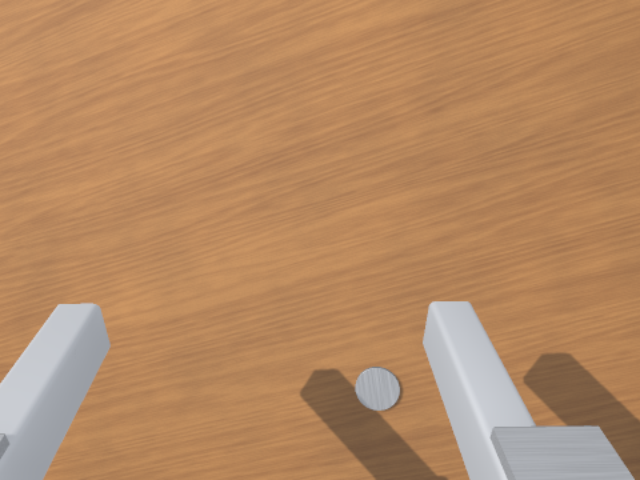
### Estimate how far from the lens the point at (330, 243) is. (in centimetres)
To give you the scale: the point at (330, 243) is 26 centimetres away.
26 centimetres from the camera.

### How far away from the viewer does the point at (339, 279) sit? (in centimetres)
26.1 centimetres.

